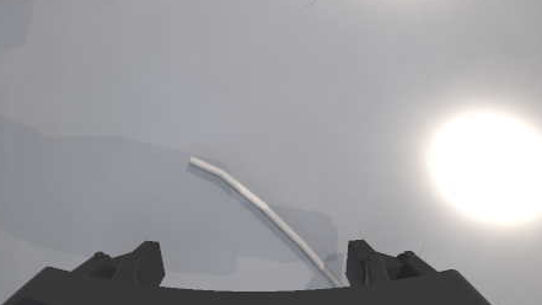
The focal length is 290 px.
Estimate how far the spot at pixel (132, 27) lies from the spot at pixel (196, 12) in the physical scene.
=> 3.4 cm
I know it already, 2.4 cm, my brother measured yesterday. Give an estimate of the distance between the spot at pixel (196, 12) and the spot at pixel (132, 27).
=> 2.4 cm
